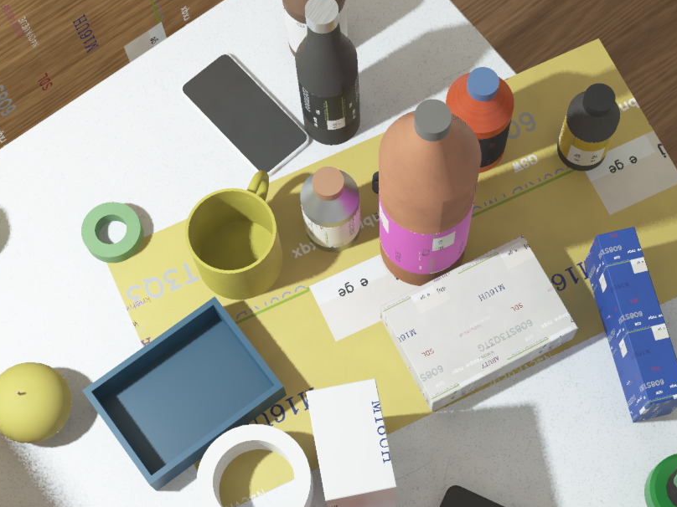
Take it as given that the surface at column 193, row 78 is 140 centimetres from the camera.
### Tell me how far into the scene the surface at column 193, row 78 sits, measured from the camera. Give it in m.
1.4

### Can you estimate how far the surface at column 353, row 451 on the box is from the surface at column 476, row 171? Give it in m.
0.263

